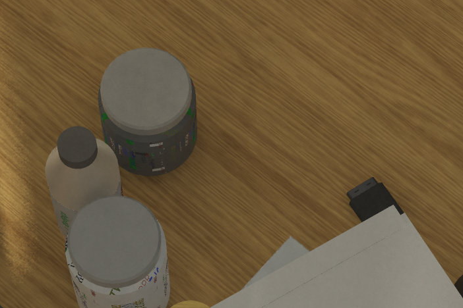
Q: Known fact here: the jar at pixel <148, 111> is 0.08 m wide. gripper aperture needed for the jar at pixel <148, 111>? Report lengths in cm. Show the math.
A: True size ≈ 8.0 cm (from the question)
So the width is 8.0 cm.
